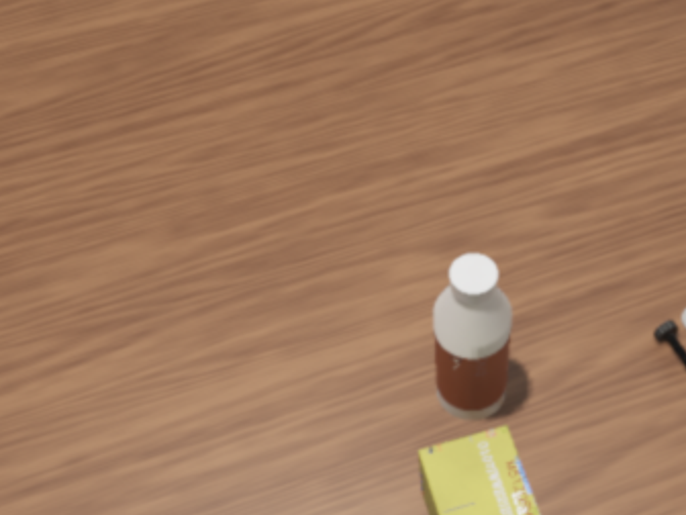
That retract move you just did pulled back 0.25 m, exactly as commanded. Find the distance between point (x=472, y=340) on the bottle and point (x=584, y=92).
Roughly 0.355 m.
